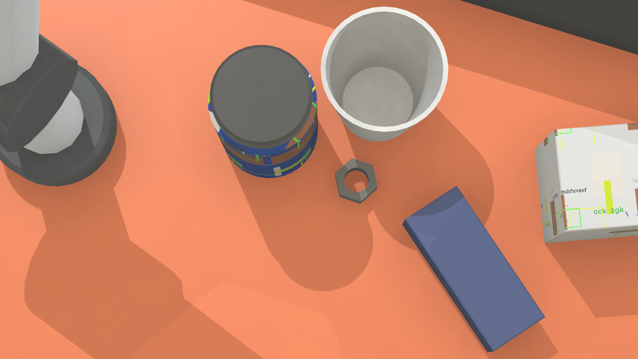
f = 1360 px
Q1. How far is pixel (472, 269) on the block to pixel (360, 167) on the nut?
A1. ~10.2 centimeters

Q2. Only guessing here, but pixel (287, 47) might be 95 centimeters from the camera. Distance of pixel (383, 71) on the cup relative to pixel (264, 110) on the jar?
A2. ~15.4 centimeters

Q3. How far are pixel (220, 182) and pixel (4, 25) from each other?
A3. ~28.4 centimeters

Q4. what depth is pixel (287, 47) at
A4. ~92.9 centimeters

